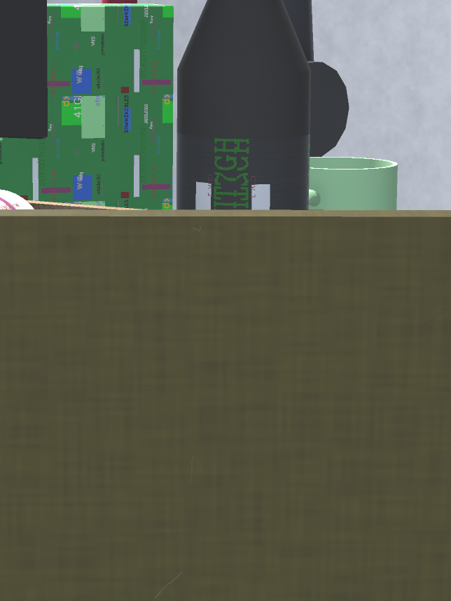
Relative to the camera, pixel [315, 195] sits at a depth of 133.3 cm.
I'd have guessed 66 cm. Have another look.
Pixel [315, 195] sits 133.3 cm from the camera.
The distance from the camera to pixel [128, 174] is 151.5 cm.
